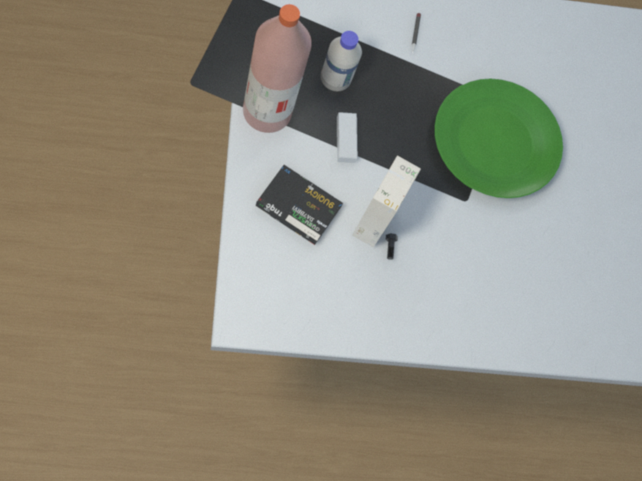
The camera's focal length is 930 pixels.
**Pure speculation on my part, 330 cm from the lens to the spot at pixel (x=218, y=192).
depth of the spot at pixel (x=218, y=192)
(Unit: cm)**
Approximately 256 cm

